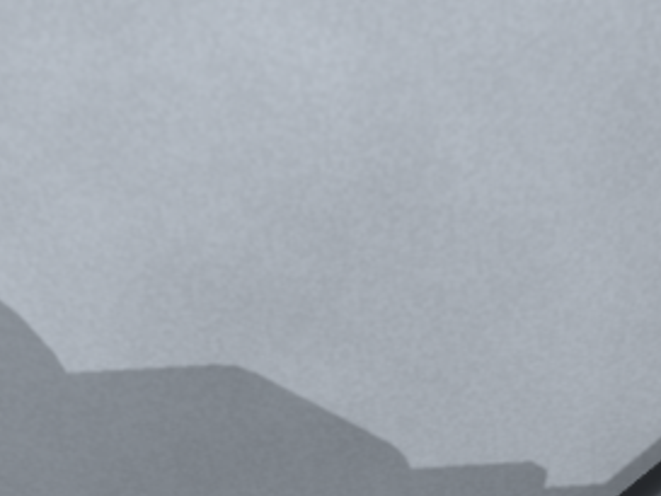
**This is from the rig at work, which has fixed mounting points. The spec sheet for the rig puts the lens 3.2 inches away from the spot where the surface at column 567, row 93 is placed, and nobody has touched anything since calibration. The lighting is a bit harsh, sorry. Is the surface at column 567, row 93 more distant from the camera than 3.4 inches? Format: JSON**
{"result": false}

